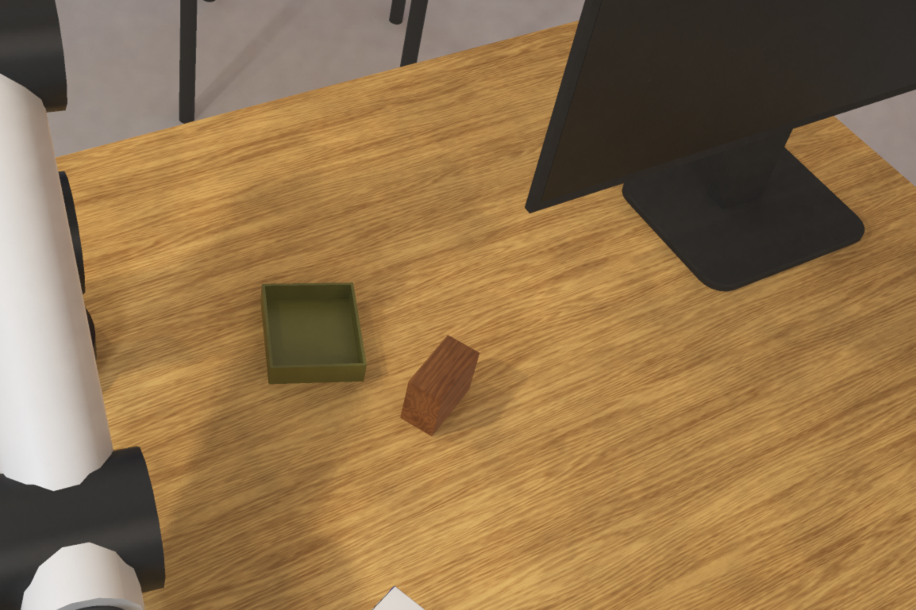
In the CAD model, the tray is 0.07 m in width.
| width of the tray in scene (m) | 0.07 |
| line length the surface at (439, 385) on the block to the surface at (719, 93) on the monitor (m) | 0.3 |
